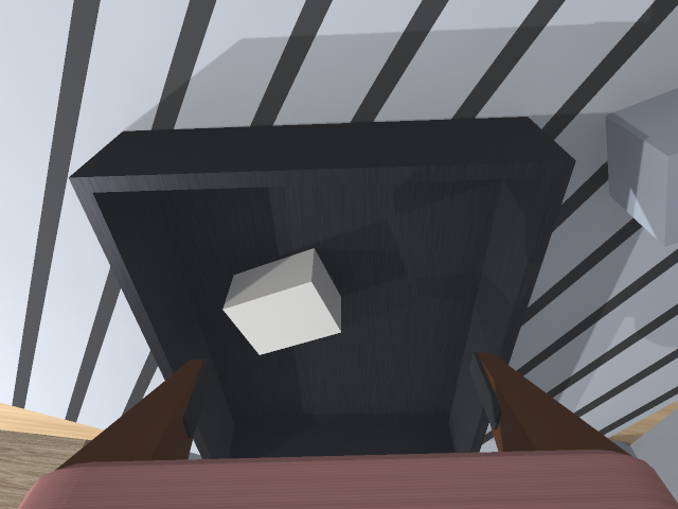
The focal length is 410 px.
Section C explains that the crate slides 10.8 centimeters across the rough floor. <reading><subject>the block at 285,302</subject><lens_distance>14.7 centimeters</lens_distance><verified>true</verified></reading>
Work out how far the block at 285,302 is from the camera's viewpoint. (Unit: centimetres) 14.7 centimeters, as you mentioned.
